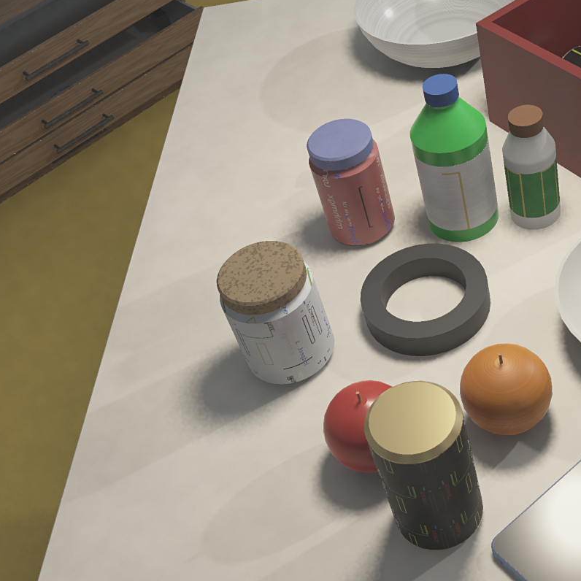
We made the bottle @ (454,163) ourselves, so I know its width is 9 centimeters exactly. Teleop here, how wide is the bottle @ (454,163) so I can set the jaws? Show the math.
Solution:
Real span = 9.0 cm (given)
Answer: 9.0 cm
